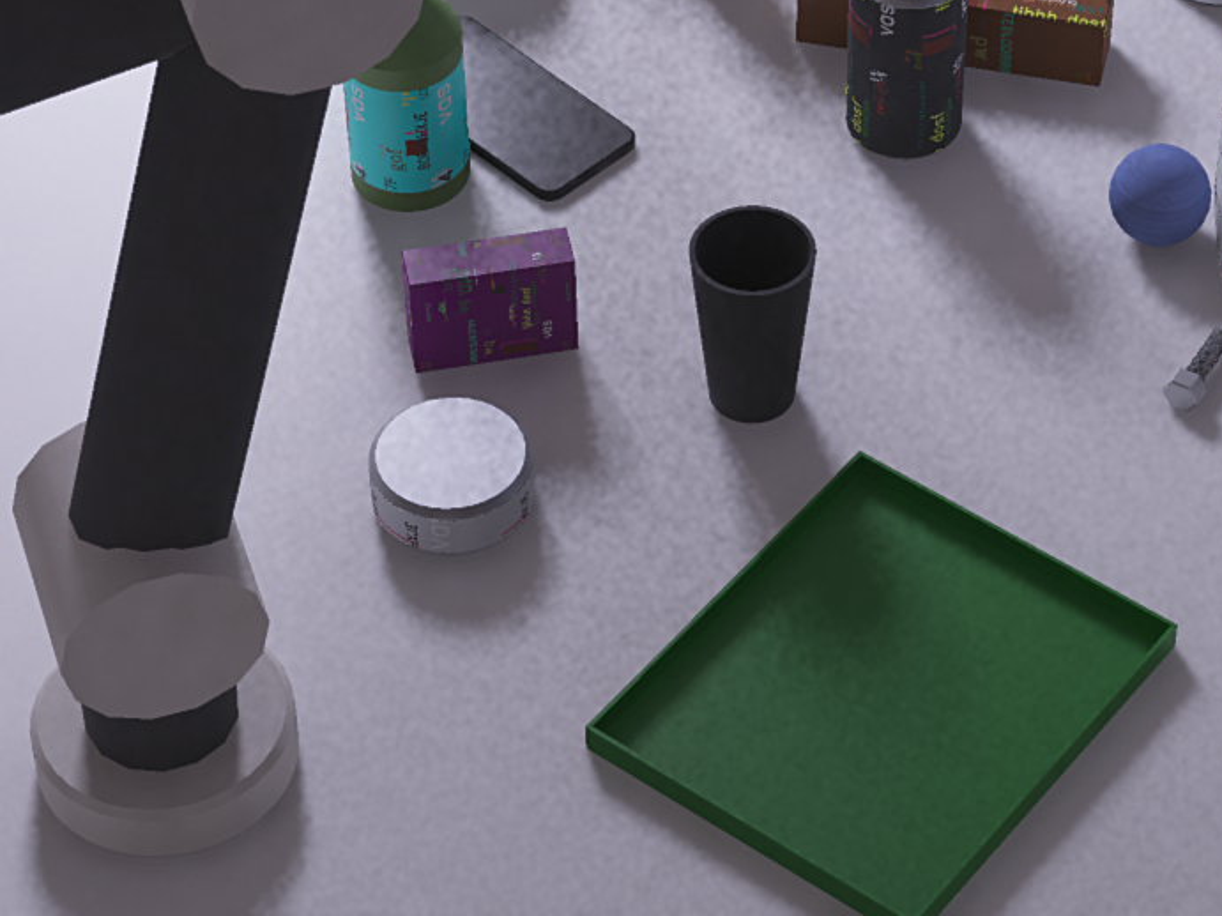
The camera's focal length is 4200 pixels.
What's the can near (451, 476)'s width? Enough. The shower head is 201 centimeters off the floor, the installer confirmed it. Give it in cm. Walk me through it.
Distance ≈ 215.2 cm
Edges: (370, 475), (533, 475)
Apparent span = 533 − 370 = 163 px
Real span = distance × apparent span ÷ focal length = 215.2 × 163 ÷ 4200 = 8.4 cm
